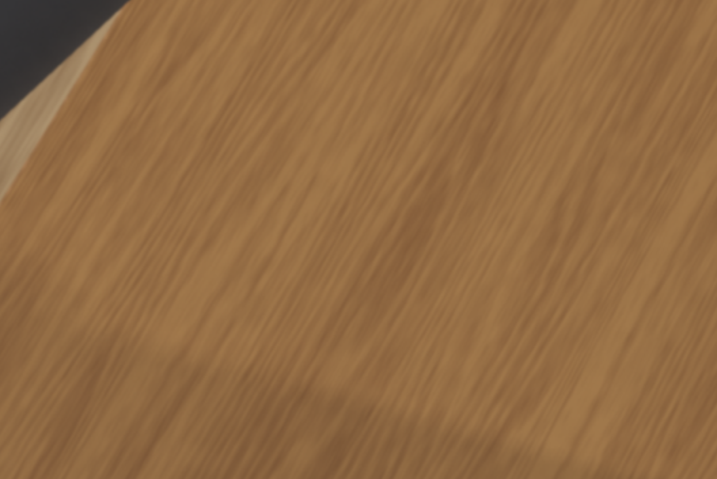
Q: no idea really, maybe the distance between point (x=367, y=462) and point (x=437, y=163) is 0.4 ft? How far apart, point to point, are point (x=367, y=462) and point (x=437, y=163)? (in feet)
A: About 0.3 ft.
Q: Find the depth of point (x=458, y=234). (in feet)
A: About 4.4 ft.
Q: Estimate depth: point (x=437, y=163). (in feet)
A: About 4.4 ft.
